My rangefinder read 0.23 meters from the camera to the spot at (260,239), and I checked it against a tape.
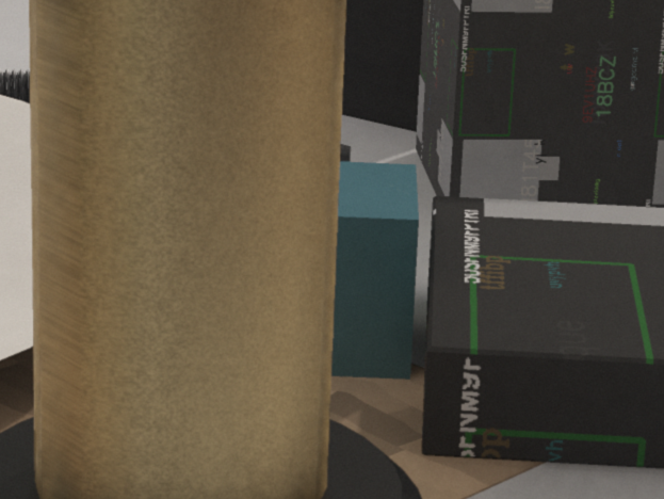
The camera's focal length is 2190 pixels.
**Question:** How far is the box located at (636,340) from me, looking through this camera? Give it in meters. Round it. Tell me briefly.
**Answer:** 0.32 meters.

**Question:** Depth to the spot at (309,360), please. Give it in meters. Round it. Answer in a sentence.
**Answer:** It's 0.24 meters away.

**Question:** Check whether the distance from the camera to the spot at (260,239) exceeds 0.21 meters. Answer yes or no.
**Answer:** yes

